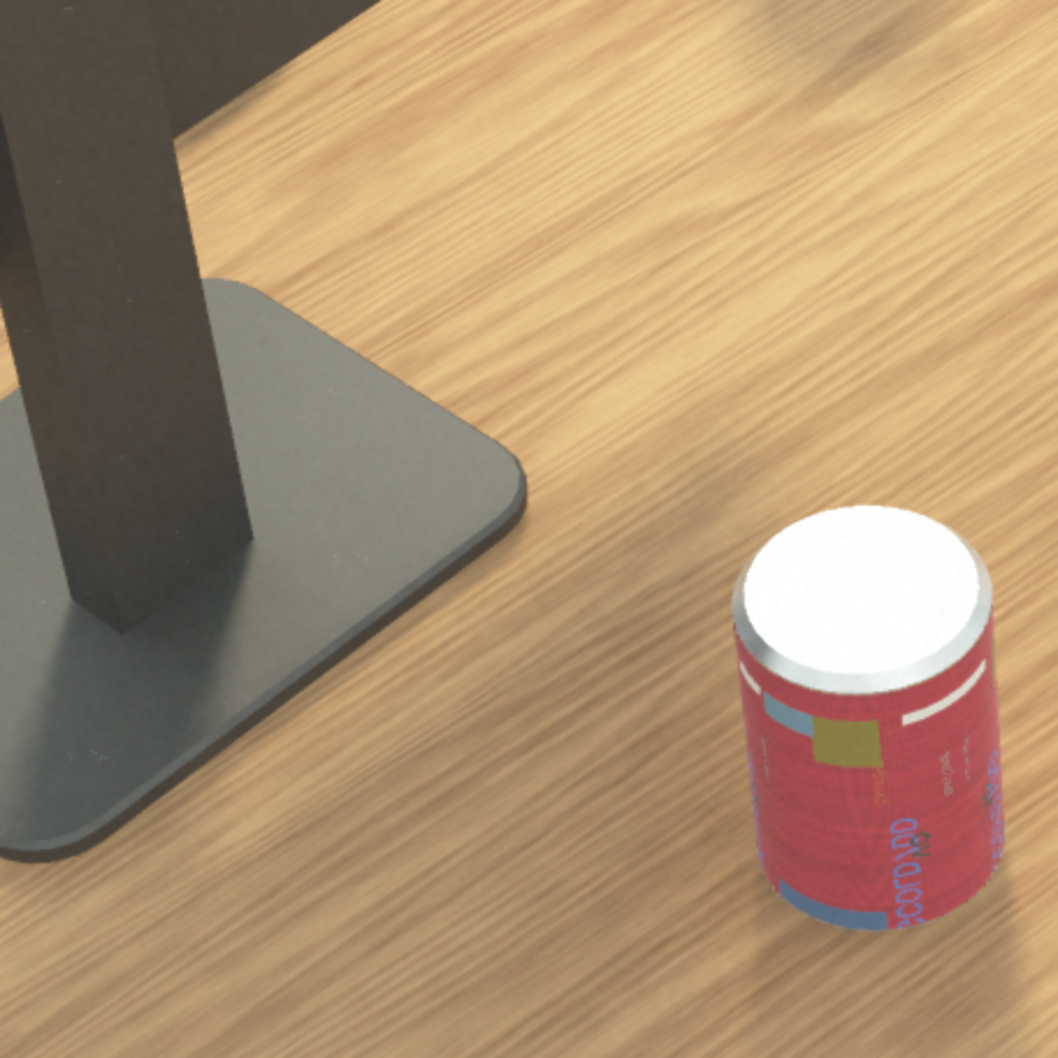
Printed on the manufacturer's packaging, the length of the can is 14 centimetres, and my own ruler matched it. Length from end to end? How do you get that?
Physical size ≈ 14.0 cm (your figure)
No estimate is needed, so the answer is 14.0 cm.
